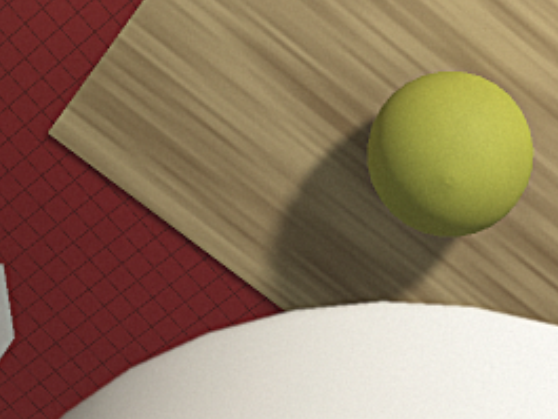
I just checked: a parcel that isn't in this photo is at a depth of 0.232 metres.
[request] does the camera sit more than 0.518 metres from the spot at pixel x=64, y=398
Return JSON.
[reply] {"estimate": false}
